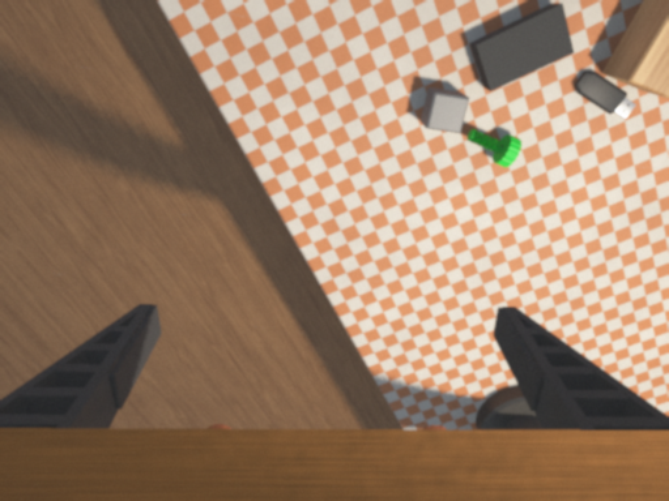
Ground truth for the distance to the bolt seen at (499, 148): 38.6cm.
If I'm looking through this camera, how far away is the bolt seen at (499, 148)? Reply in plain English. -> Along the camera's viewing axis, the bolt seen at (499, 148) is 38.6cm out.
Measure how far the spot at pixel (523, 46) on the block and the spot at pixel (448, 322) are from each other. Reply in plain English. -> A straight line from the spot at pixel (523, 46) on the block to the spot at pixel (448, 322) would be 24.8cm long.
